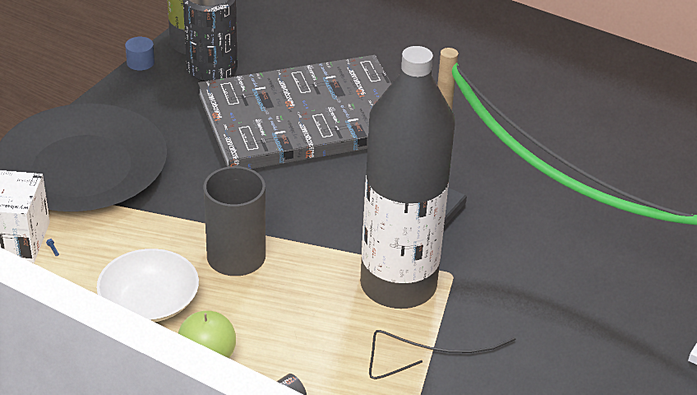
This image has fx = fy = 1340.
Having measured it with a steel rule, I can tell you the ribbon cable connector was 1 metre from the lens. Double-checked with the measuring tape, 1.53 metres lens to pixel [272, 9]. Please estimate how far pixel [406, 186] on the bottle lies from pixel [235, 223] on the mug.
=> roughly 0.17 metres
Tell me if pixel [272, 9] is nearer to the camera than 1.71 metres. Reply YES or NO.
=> YES
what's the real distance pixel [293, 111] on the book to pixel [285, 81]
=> roughly 0.05 metres
